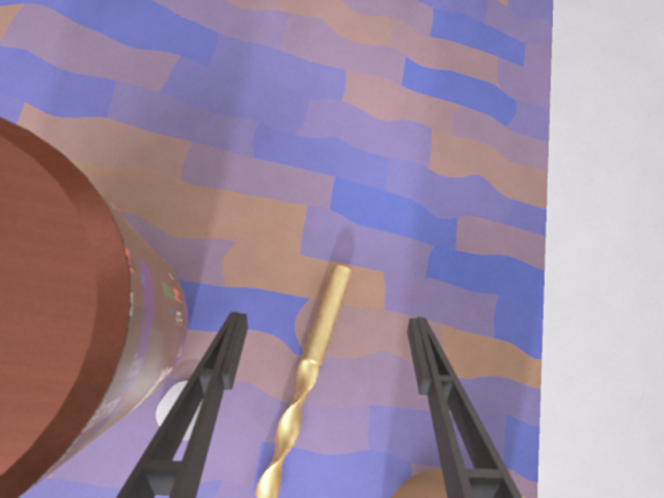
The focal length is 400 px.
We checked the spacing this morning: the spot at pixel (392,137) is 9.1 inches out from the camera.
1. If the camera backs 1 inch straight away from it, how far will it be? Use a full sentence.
That comes to 10.1 inches.
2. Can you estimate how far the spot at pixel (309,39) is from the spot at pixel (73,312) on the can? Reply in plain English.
Straight-line distance, the spot at pixel (73,312) on the can to the spot at pixel (309,39): 8.3 inches.
